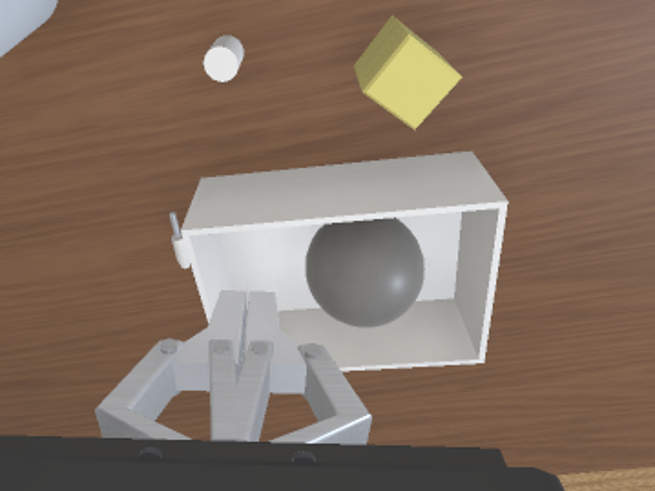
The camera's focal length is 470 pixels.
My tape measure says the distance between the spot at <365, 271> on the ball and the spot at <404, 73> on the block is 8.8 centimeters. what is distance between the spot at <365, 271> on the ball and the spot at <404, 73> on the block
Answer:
8.8 centimeters.
